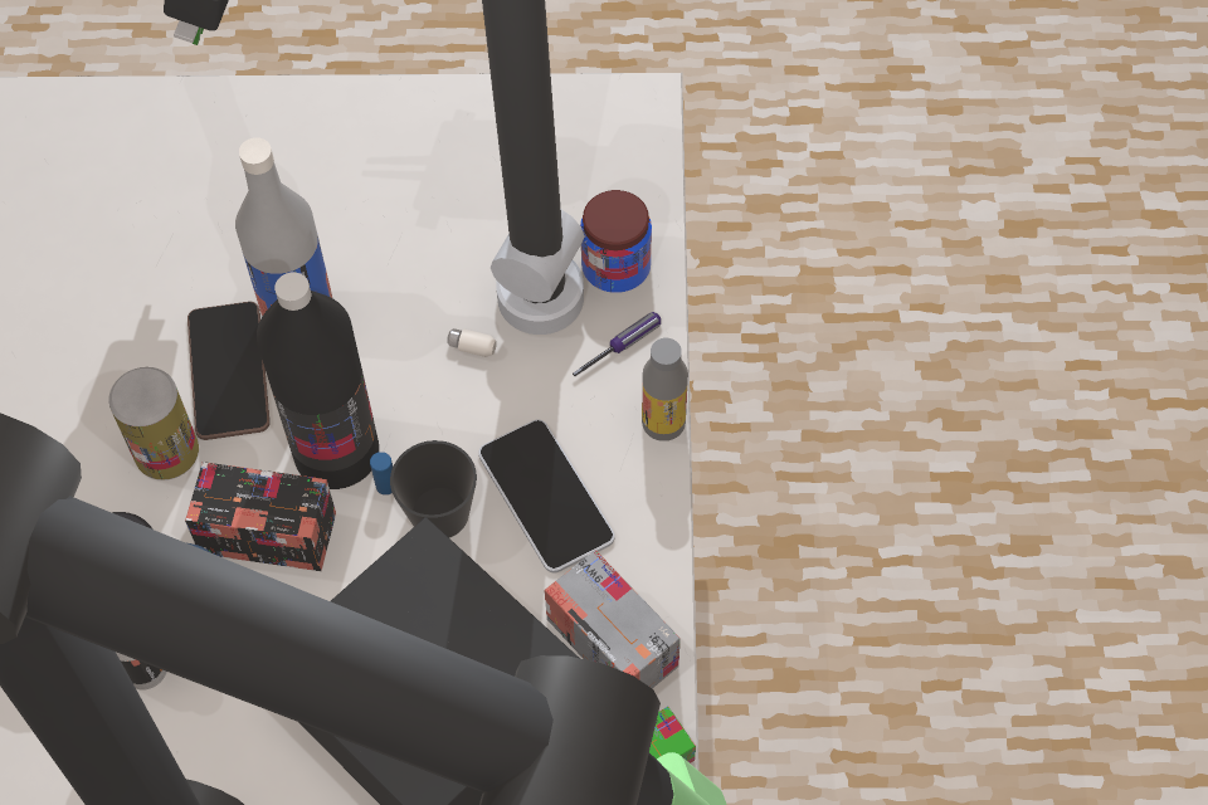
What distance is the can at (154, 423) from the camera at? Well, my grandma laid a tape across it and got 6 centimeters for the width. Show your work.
Physical size ~ 6.0 cm (from the question)
Edge pixels: (124, 435), (185, 410)
Apparent size = sqrt((185 - 124)**2 + (435 - 410)**2) = 66 px
Focal length ~ 2000 px
Distance from the camera = focal length * physical size / apparent size = 2000 * 6.0 / 66 = 181.8 cm
